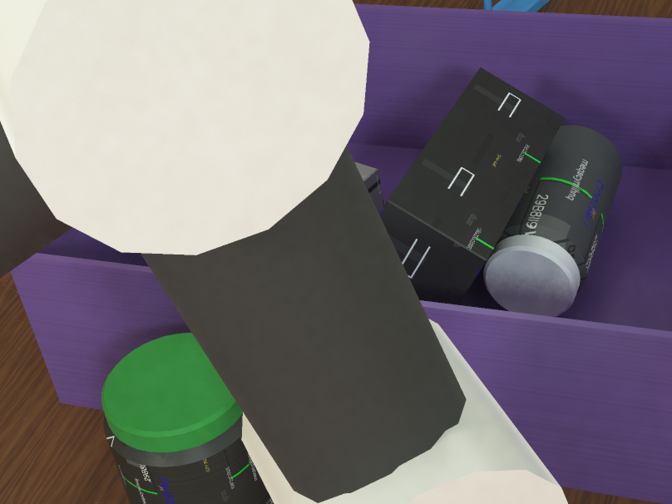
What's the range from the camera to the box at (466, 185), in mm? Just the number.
790

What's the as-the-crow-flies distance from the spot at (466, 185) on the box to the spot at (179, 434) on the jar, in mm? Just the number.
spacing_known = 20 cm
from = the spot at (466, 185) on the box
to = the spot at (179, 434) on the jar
200

